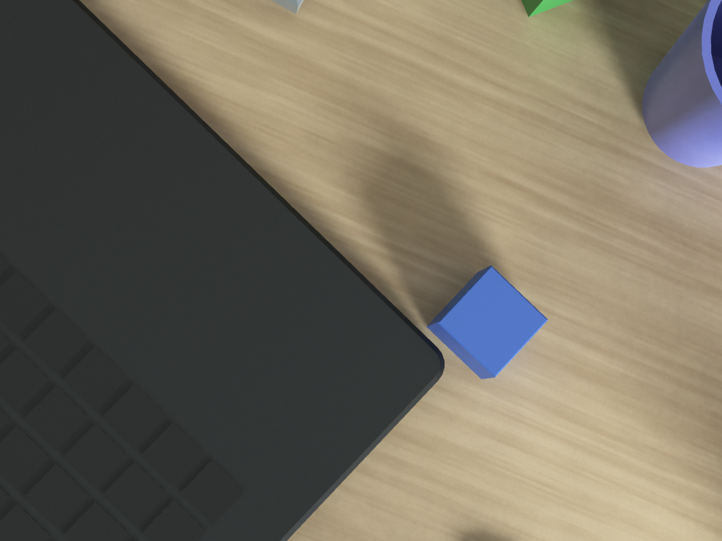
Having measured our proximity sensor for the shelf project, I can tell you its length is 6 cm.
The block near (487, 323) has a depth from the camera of 58 cm.
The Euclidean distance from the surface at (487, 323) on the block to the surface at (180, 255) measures 11 cm.
